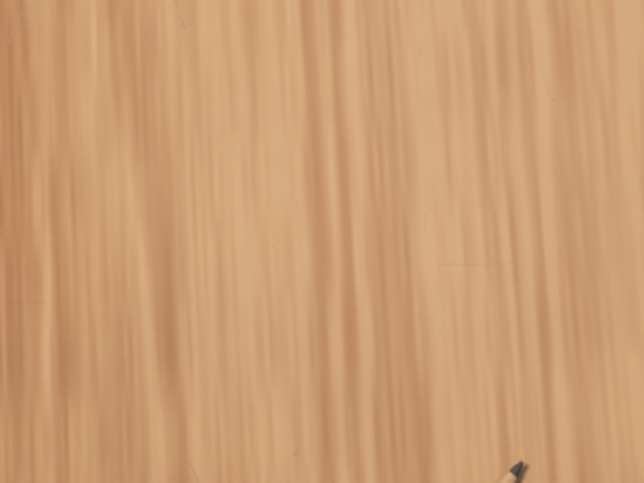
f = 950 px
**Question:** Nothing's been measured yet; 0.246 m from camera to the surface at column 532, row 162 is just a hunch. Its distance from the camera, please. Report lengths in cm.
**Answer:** about 27.4 cm

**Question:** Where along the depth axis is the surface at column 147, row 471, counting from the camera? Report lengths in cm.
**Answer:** about 29.6 cm

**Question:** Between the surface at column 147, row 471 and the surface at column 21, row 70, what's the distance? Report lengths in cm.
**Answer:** about 14.1 cm

